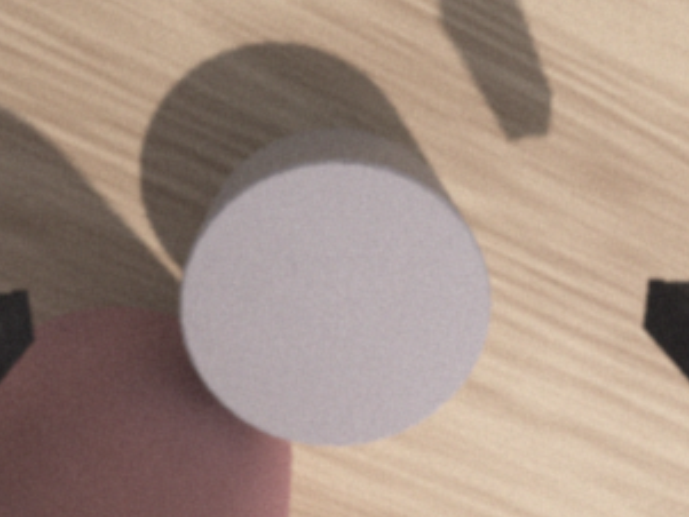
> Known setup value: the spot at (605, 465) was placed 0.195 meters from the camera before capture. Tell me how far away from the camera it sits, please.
0.195 meters
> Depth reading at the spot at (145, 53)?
0.157 meters
